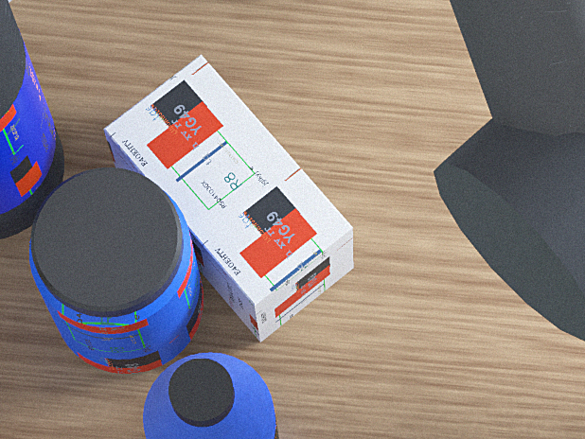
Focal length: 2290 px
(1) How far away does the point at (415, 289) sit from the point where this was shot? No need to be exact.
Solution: 126 centimetres
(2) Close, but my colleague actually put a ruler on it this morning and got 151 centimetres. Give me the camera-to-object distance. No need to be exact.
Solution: 151 centimetres
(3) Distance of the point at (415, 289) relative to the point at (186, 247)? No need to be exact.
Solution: 19 centimetres
